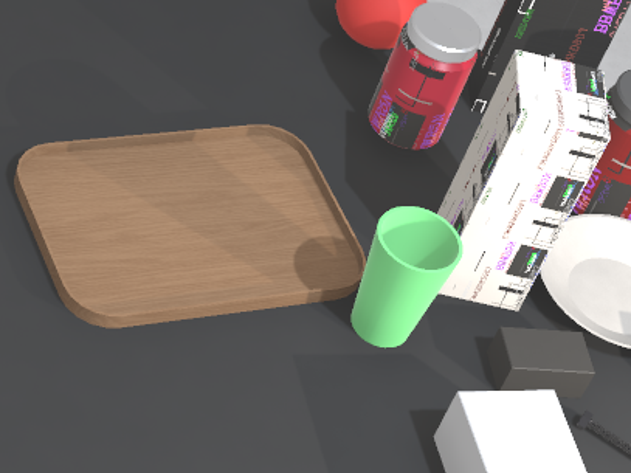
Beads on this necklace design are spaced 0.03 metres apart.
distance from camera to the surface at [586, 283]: 1.79 metres.
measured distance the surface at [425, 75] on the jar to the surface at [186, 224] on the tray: 0.23 metres.
